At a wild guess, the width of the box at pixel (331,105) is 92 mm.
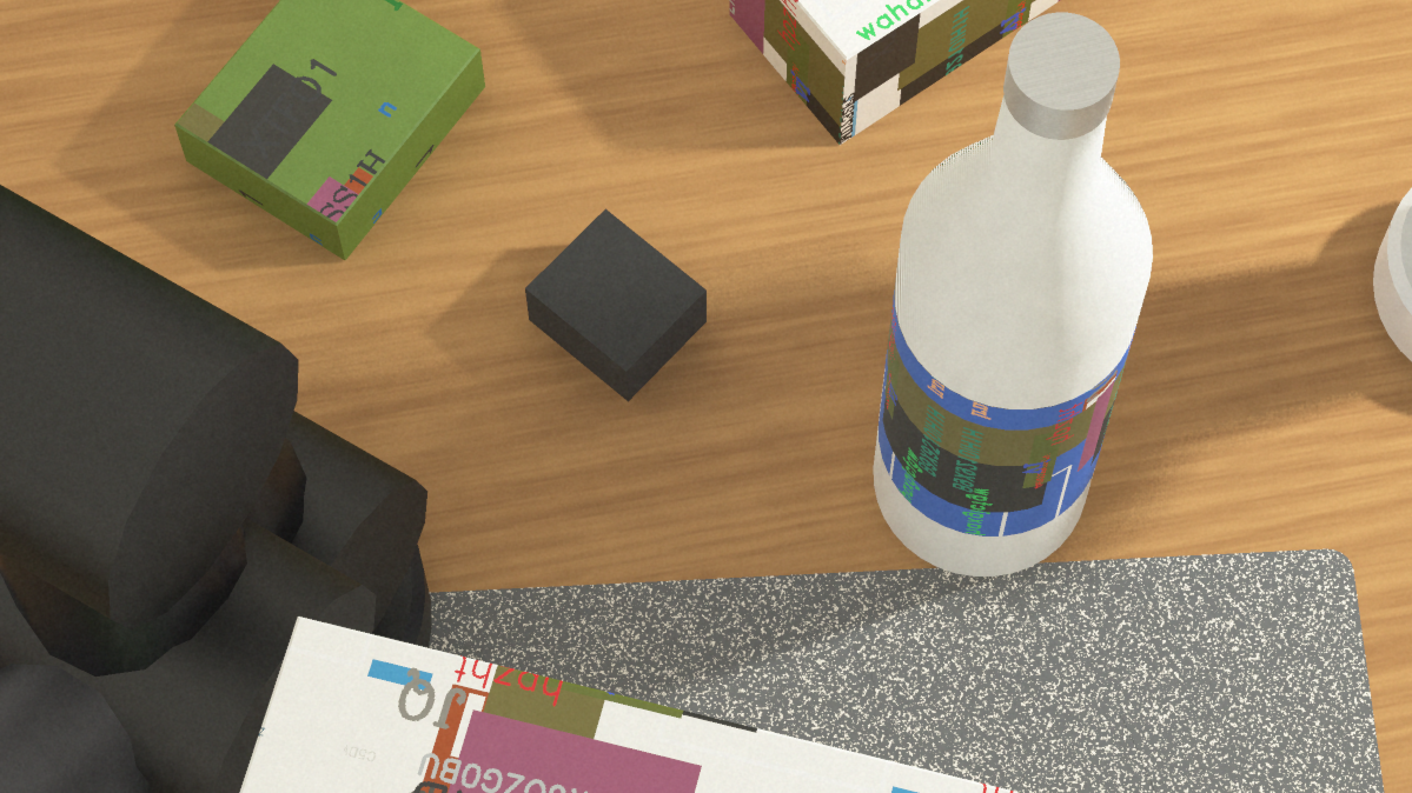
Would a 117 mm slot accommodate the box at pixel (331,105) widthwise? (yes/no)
yes
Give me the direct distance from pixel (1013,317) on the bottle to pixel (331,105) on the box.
roughly 327 mm
